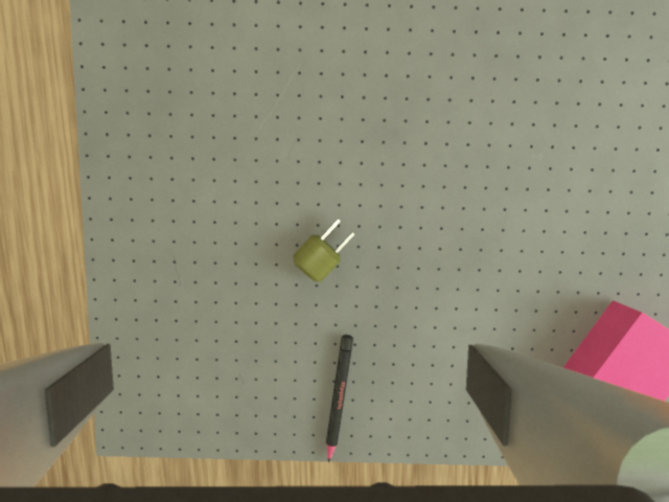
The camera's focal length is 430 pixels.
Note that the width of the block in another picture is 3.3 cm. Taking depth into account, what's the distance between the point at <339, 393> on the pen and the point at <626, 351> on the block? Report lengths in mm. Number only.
188

